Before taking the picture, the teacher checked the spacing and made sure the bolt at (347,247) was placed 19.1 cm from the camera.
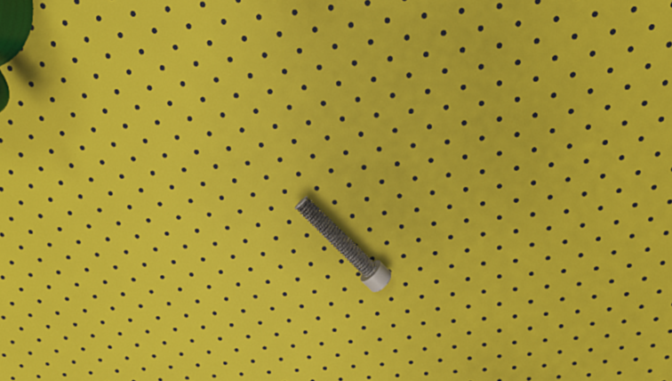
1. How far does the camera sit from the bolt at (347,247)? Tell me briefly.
The camera is separated from the bolt at (347,247) by 19.1 cm.
